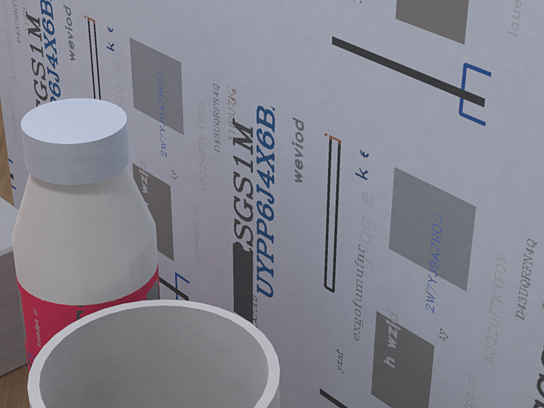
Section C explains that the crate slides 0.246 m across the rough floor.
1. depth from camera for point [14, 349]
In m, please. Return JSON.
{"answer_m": 0.417}
